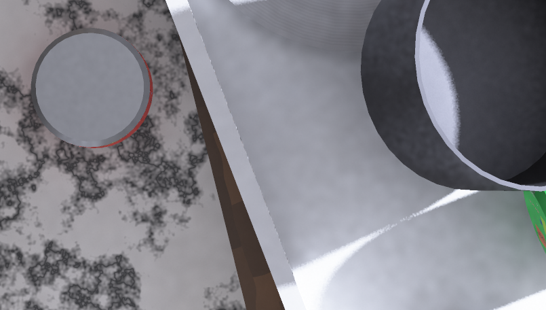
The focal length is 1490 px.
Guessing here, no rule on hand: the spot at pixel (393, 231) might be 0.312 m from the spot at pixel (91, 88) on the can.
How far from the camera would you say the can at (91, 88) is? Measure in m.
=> roughly 1.056 m
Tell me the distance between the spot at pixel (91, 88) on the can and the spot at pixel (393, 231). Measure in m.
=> roughly 0.242 m
